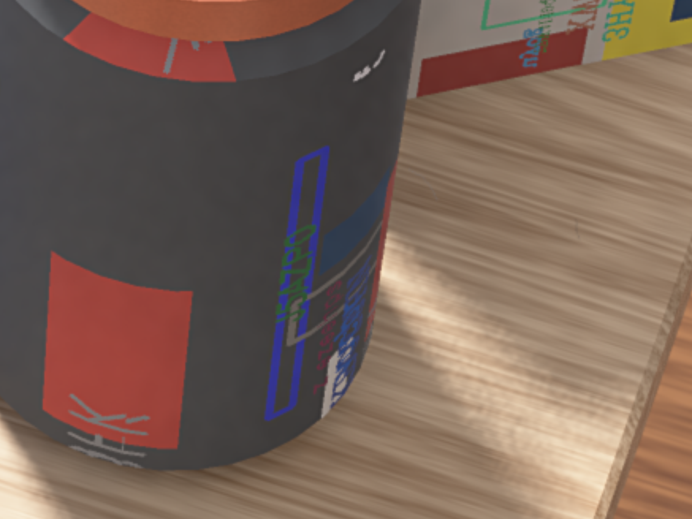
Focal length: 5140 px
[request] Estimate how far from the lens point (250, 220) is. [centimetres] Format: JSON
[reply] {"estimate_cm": 90.5}
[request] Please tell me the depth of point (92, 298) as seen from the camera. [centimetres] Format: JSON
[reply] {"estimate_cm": 92.8}
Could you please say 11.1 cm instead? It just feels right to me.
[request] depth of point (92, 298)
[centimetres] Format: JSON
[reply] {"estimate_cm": 92.8}
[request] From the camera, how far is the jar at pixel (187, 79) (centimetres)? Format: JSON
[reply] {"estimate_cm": 86.9}
